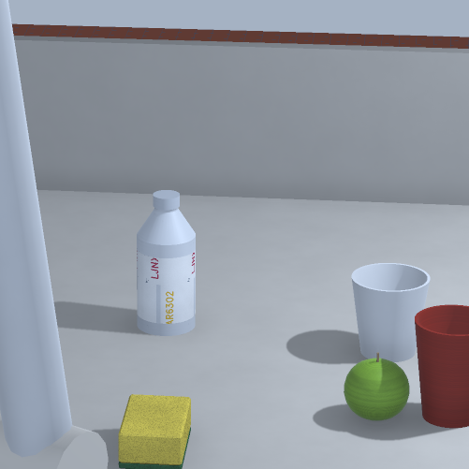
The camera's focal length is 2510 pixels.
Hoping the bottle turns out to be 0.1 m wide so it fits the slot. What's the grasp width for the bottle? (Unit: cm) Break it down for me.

Depth ~ 279.8 cm
Edges: (137, 263), (195, 263)
Apparent size = 195 - 137 = 58 px
Physical size = depth * apparent size / focal length = 279.8 * 58 / 2510 = 6.5 cm
